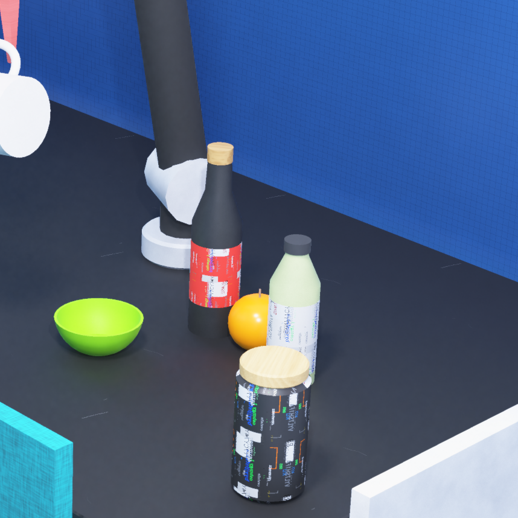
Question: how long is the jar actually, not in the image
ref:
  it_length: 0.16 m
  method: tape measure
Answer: 0.16 m

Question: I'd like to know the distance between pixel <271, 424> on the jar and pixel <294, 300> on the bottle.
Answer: About 0.26 m

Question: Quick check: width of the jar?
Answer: About 0.07 m

